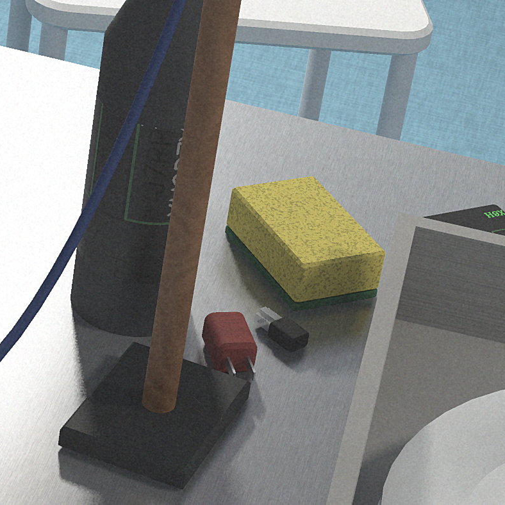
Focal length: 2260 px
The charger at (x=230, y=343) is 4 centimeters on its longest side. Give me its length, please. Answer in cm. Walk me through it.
True span ≈ 4.0 cm (given)
No estimate is needed, so the answer is 4.0 cm.
